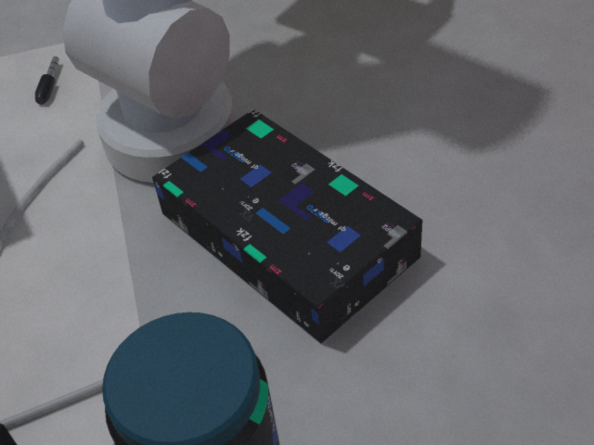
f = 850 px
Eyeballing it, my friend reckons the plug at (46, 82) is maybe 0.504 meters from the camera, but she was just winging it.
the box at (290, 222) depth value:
0.568 meters
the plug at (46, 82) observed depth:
0.733 meters
